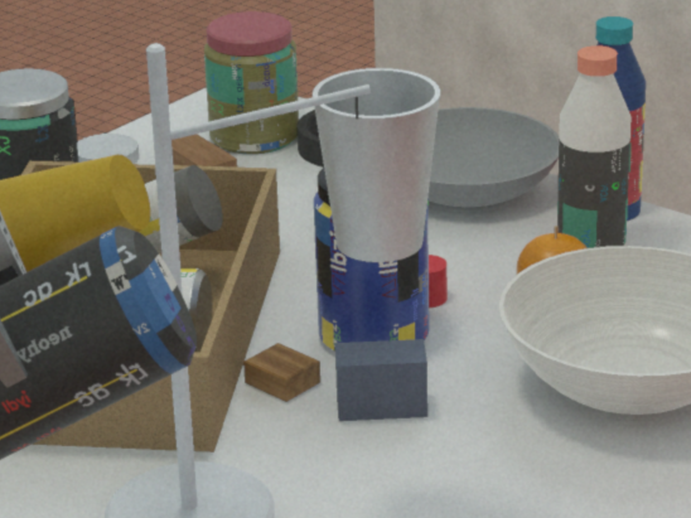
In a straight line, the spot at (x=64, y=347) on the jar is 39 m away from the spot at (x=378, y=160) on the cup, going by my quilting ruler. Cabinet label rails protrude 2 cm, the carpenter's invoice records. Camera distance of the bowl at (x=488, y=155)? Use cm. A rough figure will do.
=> 183 cm
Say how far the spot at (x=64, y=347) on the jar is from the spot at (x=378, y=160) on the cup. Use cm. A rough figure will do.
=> I think there's been a mix-up: it looks like 39 cm, not 39 m.
